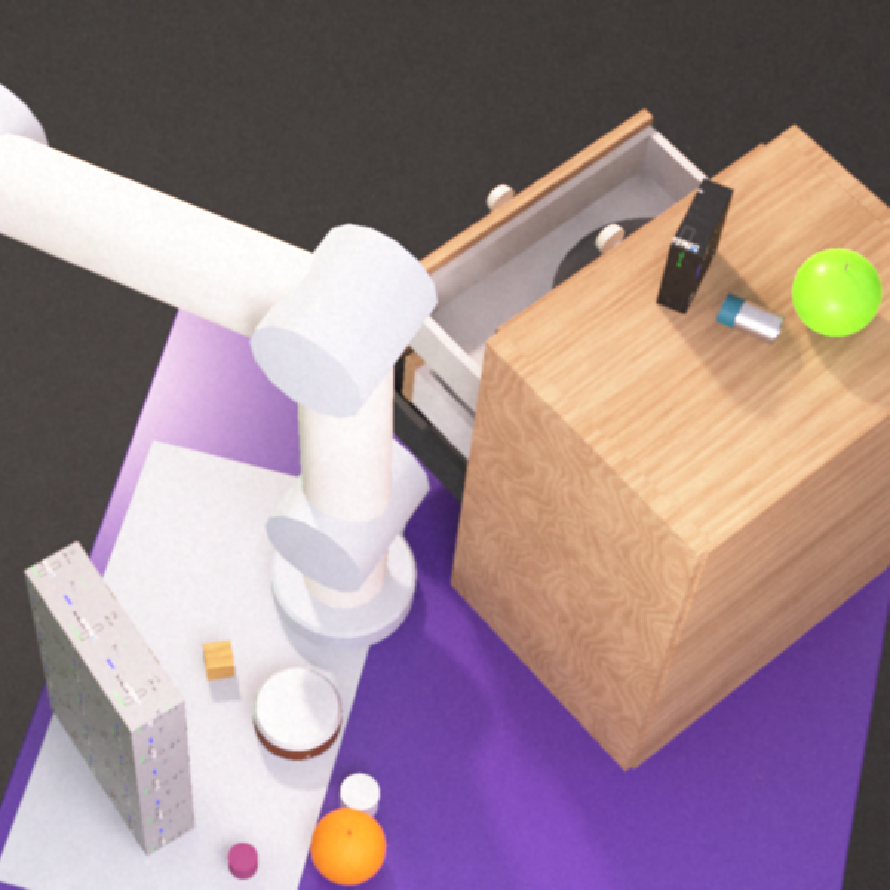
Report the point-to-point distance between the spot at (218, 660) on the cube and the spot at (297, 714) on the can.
0.1 m

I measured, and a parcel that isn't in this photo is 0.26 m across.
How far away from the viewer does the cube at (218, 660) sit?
2.3 m

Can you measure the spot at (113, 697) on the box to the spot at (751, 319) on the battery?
0.61 m

